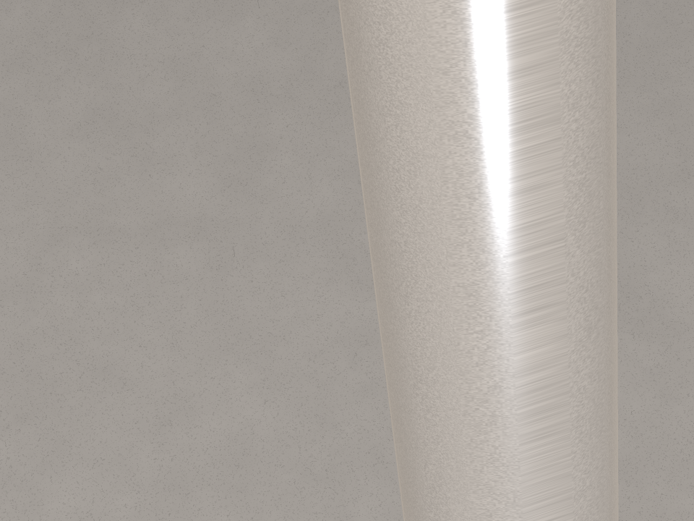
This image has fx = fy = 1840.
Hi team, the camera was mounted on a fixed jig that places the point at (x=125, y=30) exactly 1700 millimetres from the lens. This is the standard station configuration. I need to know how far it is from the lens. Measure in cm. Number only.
170
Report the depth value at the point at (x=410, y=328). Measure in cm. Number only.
42.1
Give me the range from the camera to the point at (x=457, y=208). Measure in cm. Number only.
38.8
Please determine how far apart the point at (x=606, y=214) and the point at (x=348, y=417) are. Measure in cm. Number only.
104.8
